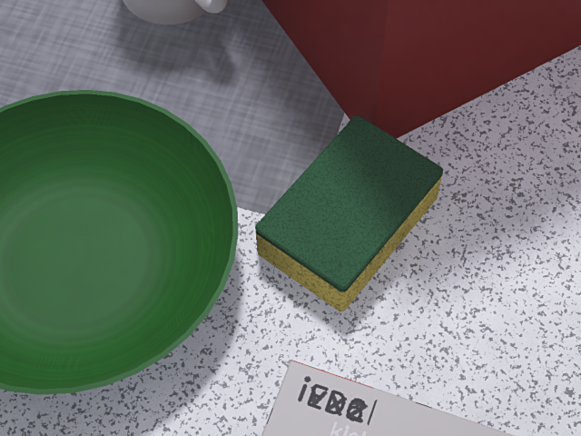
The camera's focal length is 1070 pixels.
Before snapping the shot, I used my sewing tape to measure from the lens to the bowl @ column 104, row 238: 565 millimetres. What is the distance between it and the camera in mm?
565 millimetres
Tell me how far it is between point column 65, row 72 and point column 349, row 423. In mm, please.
285 millimetres
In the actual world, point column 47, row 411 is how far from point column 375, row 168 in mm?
205 millimetres
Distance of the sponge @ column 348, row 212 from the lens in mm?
542 millimetres
